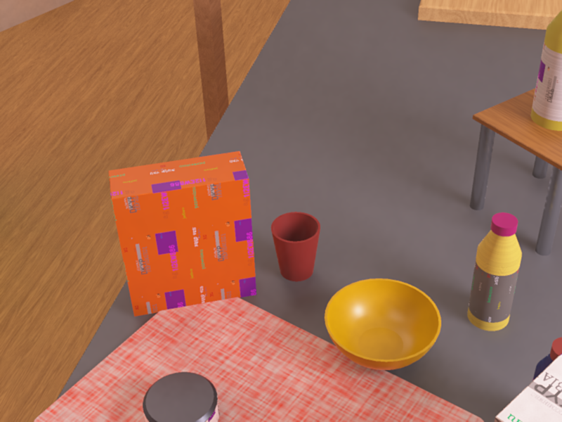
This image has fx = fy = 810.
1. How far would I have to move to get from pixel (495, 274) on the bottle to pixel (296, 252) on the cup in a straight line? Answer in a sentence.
A string stretched from pixel (495, 274) on the bottle to pixel (296, 252) on the cup would measure 260 mm.
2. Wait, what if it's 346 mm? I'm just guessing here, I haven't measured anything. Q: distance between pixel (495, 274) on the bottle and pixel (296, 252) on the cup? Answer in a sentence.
Between pixel (495, 274) on the bottle and pixel (296, 252) on the cup, the distance is 260 mm.
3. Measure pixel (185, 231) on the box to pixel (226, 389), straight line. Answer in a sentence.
Measured in 3D, the distance from pixel (185, 231) on the box to pixel (226, 389) is 199 mm.
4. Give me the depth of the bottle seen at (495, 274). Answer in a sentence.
The z-distance from the camera to the bottle seen at (495, 274) is 979 mm.
